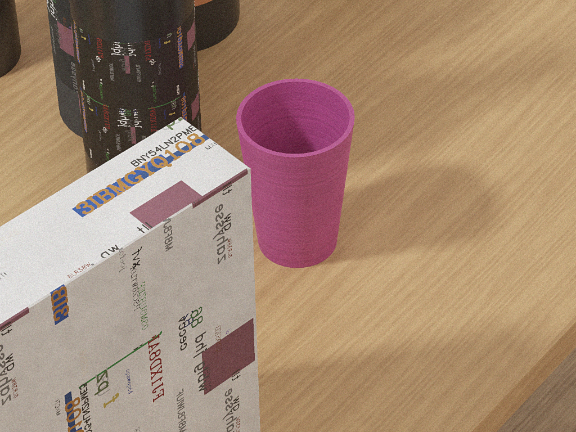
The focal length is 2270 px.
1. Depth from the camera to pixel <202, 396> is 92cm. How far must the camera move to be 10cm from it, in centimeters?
82cm.
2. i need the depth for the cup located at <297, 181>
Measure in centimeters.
Around 99.5cm.
